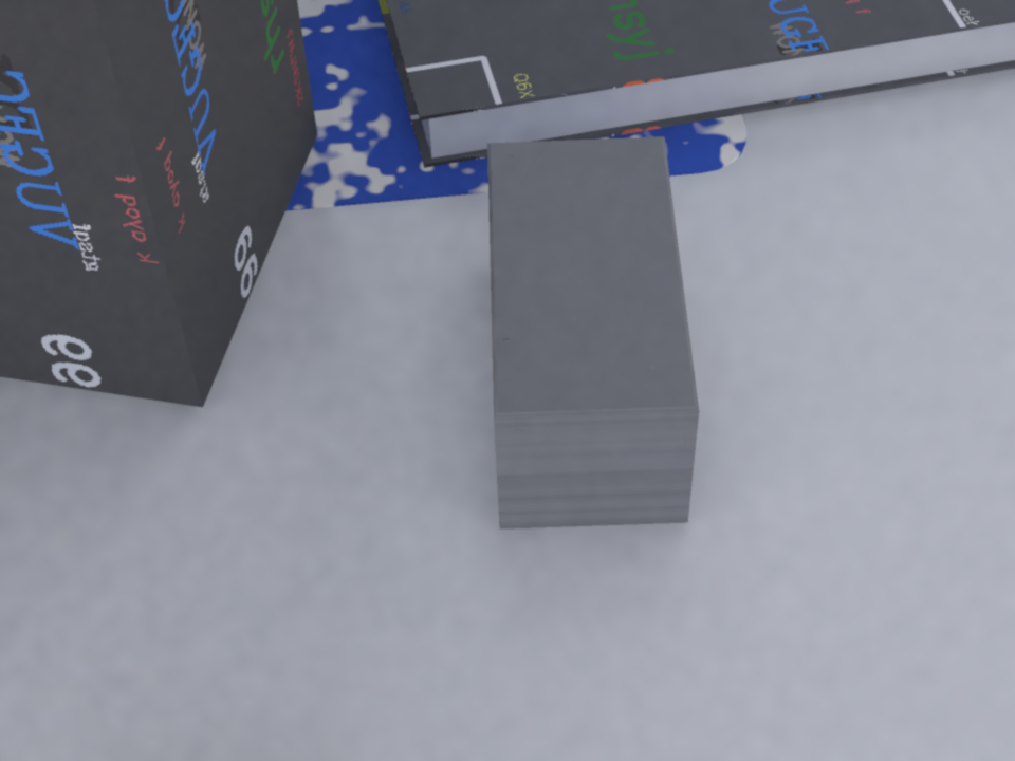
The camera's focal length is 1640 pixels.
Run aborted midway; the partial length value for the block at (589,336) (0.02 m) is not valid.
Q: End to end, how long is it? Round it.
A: ~0.07 m
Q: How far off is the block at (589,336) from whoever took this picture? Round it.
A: ~0.27 m
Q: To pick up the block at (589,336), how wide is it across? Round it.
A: ~0.03 m
